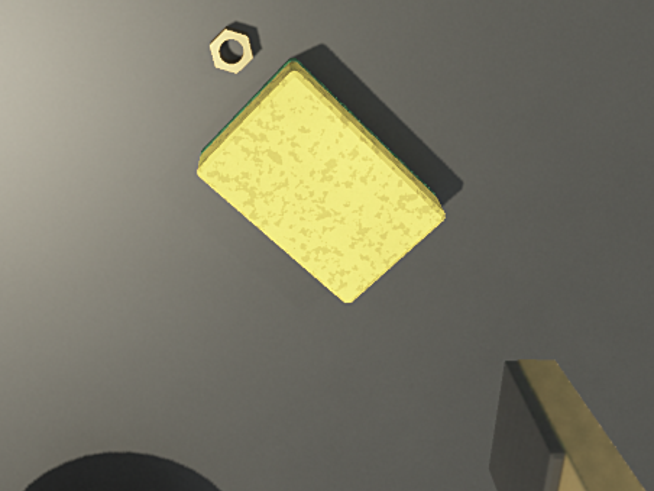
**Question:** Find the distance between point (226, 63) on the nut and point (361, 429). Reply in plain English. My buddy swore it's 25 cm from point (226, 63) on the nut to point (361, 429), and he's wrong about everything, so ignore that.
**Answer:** Estimated: 20.6 cm.

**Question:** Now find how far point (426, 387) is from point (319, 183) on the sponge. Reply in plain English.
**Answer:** It comes to 13.8 cm.

